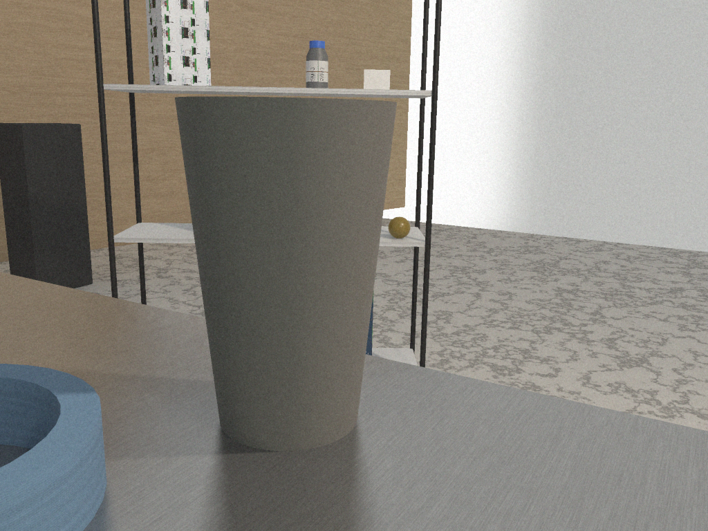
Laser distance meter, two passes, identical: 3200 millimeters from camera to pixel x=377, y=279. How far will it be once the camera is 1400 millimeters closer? That would be 1800 millimeters.
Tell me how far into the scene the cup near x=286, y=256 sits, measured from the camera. 188 millimeters from the camera.
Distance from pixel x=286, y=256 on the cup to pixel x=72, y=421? I get 75 millimeters.
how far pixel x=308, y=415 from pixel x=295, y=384 Straight line: 12 millimeters.
